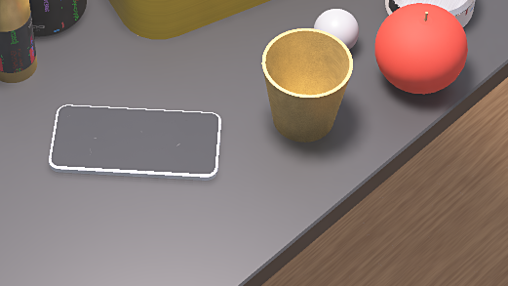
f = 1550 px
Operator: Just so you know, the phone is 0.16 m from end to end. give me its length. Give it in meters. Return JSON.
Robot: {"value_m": 0.16}
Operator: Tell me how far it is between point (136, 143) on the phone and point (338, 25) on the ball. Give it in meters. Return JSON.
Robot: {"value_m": 0.23}
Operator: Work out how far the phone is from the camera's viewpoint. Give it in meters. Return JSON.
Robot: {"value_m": 1.49}
